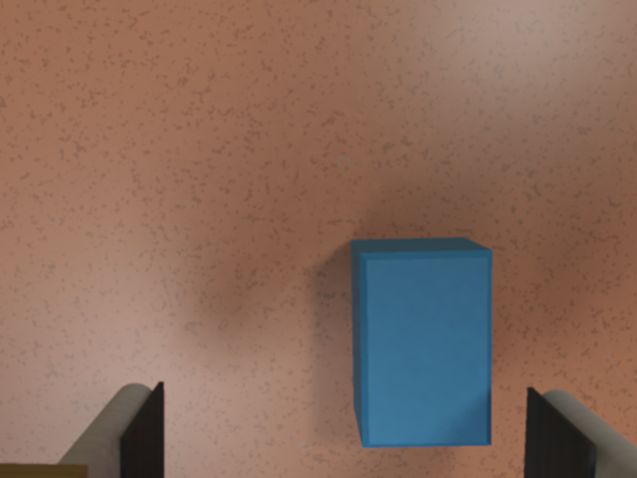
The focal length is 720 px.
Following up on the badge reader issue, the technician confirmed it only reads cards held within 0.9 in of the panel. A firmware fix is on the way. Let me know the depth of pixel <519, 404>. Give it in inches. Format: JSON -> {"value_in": 7.8}
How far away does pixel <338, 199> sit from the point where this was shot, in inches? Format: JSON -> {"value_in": 7.5}
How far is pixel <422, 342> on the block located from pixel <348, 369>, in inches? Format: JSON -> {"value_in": 1.5}
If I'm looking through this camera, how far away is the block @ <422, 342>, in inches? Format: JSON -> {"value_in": 6.4}
